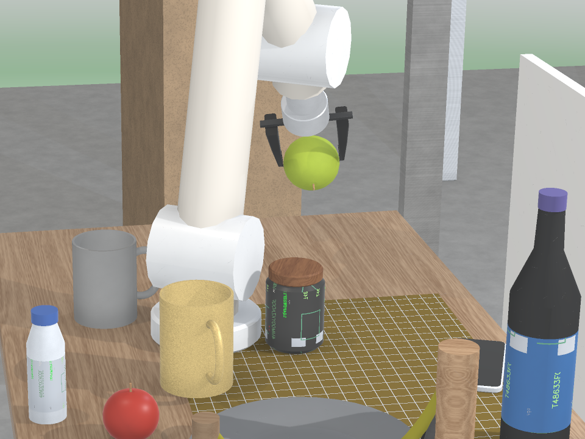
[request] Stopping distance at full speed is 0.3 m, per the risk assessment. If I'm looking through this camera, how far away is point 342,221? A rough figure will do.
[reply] The camera is 2.5 m from point 342,221.
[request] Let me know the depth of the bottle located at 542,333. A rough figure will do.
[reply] Somewhere near 1.7 m.
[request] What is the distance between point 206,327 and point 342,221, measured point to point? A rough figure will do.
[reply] I get 0.7 m.
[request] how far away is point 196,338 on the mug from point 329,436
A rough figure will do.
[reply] Close to 0.2 m.
